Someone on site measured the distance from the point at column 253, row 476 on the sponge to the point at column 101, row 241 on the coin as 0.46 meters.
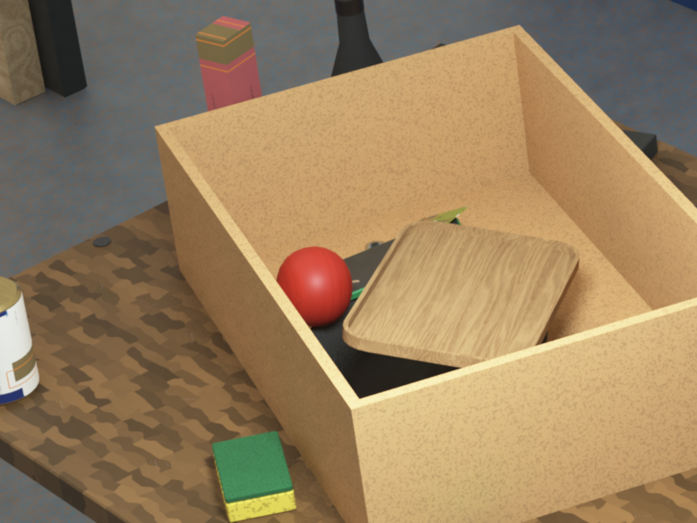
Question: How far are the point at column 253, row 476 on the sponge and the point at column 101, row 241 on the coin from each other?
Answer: 0.46 meters

